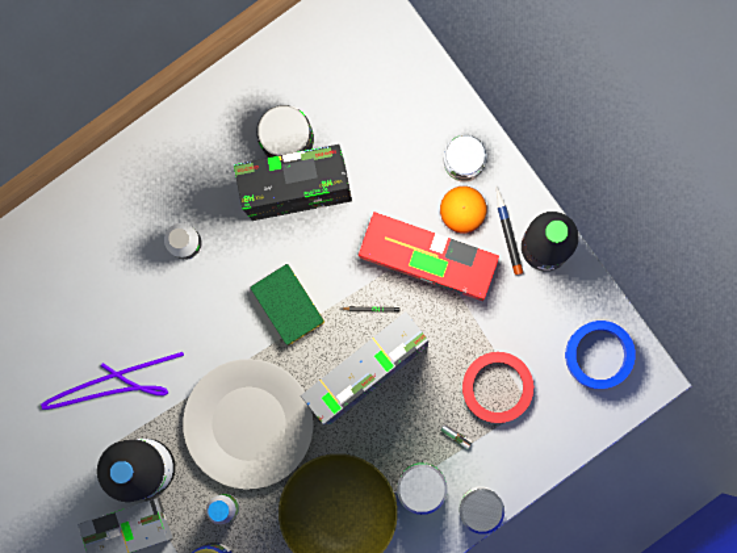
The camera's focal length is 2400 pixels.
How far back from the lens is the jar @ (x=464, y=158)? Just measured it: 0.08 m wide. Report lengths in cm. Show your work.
Actual size ≈ 8.0 cm (given)
Endpoints: (444, 158), (485, 158)
Size in the image = 485 − 444 = 41 px
Distance from the camera = focal length × actual size ÷ size in the image = 2400 × 8.0 ÷ 41 = 468.3 cm
